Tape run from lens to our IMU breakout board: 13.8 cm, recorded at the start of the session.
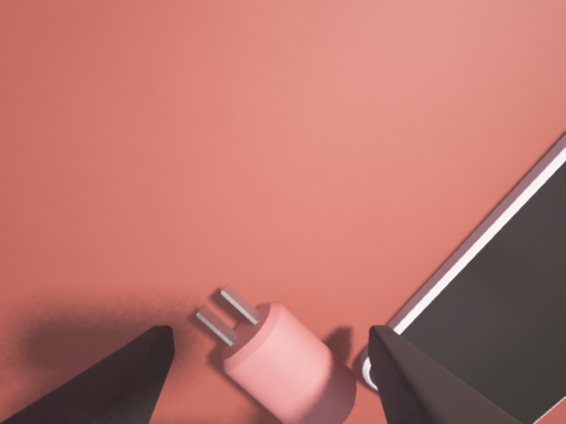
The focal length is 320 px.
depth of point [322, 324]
Around 12.9 cm.
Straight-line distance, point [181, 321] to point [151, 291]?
That's roughly 1.8 cm.
